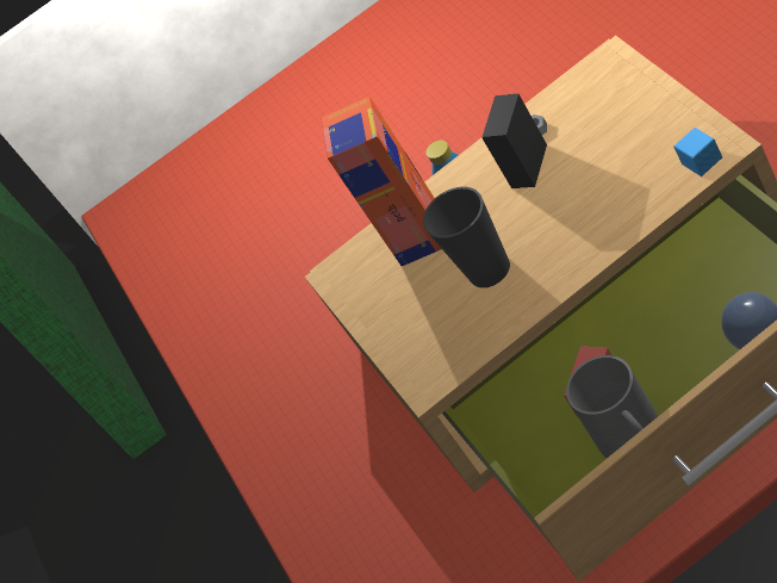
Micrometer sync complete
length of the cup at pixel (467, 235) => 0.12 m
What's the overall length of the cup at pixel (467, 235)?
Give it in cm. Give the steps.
Actual size = 12.0 cm (as stated)
There's nothing to calculate: the length is 12.0 cm.
